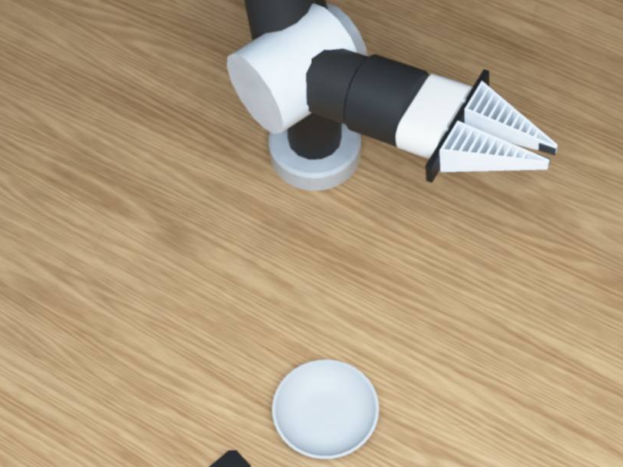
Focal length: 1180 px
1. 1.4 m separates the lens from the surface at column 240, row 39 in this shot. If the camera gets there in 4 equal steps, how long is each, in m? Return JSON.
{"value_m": 0.35}
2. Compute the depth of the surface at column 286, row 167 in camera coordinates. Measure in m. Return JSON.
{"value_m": 1.267}
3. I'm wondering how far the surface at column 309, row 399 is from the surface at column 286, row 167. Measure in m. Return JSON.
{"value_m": 0.259}
